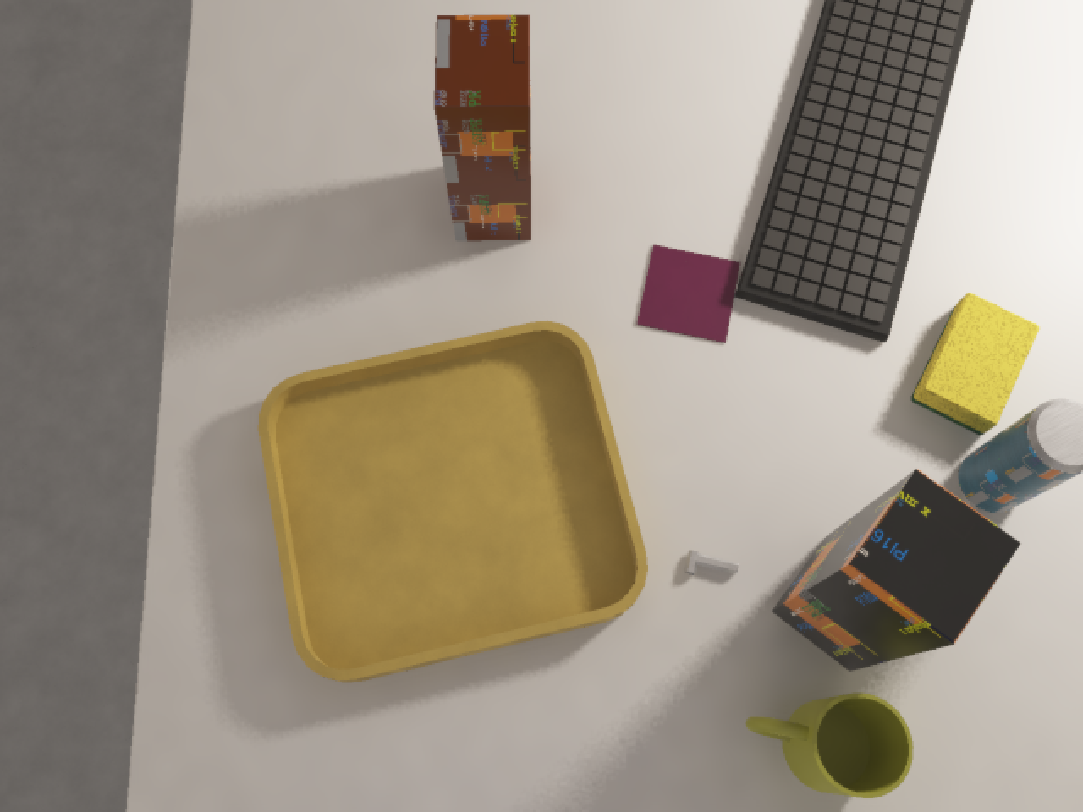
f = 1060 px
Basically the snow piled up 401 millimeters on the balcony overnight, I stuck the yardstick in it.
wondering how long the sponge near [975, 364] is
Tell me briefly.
Approximately 102 millimeters.
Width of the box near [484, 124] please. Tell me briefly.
Somewhere near 65 millimeters.
